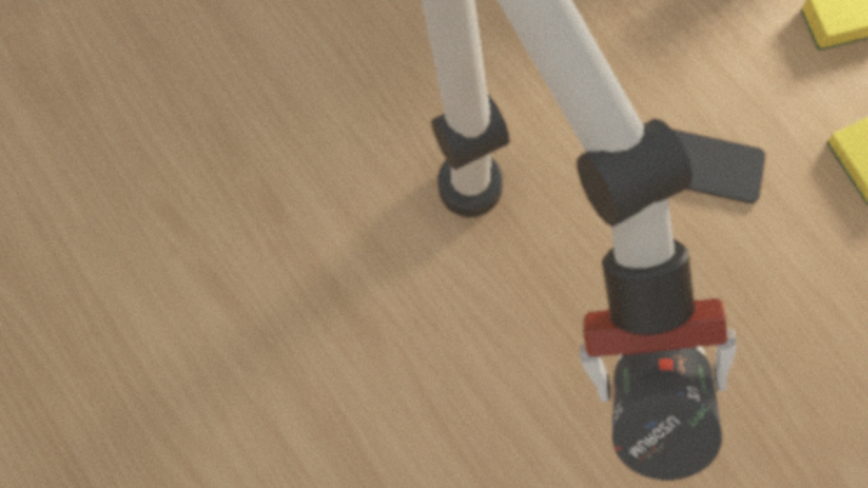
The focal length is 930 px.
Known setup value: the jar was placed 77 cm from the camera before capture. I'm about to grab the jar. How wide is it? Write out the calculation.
Depth = 77.0 cm (as stated)
Edges: (612, 421), (718, 410)
Span in pixels = sqrt((718 - 612)^2 + (421 - 410)^2) = 107 px
Physical span = depth * span in pixels / focal length = 77.0 * 107 / 930 = 8.9 cm
